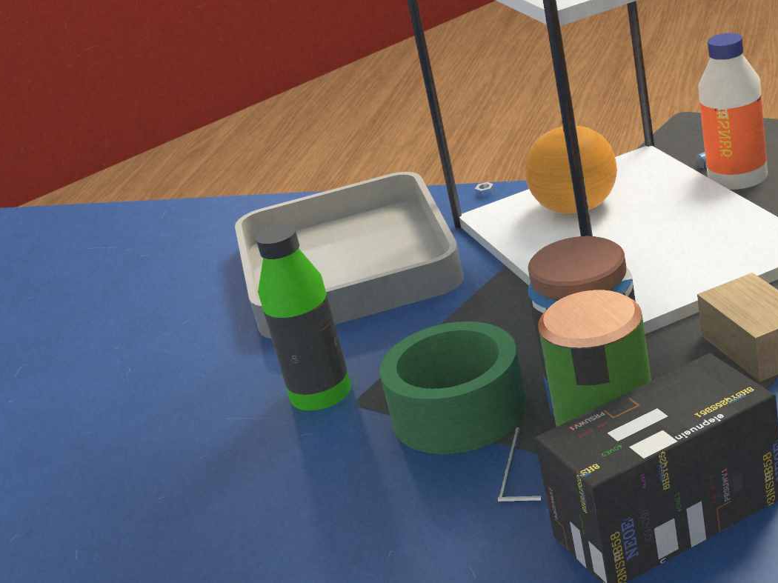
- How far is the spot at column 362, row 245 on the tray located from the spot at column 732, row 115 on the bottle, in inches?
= 14.1
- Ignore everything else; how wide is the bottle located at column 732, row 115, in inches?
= 2.1
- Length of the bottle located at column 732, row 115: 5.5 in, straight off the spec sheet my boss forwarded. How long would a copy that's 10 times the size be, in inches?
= 55
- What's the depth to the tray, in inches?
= 49.6
